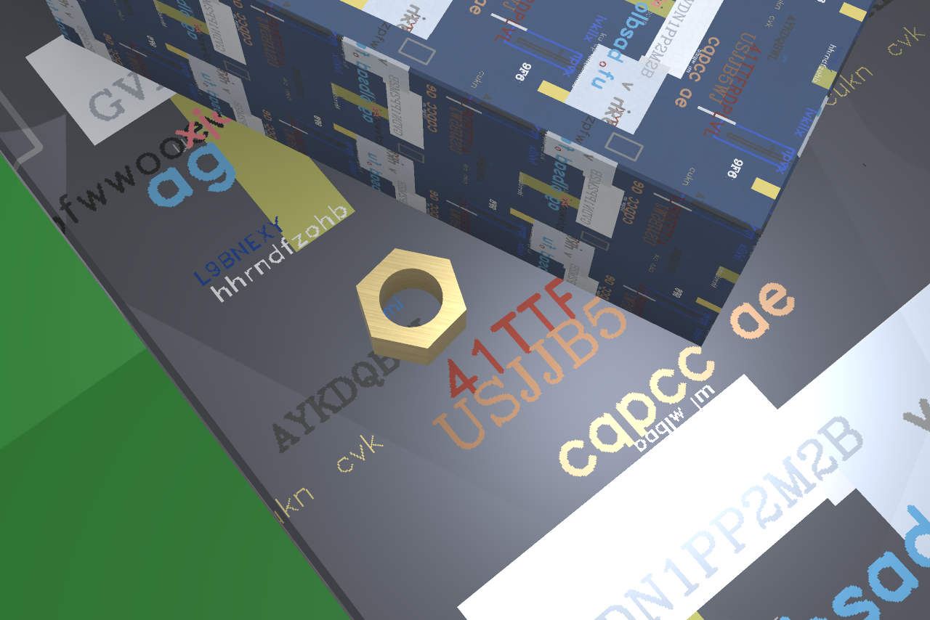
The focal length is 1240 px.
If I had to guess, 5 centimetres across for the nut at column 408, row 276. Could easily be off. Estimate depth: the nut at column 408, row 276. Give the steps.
Physical span ≈ 2.6 cm
Edges: (364, 321), (460, 292)
Span in the image = sqrt((460 - 364)^2 + (321 - 292)^2) = 100 px
Distance from the camera = focal length * physical span / span in the image = 1240 * 2.6 / 100 = 32.2 cm
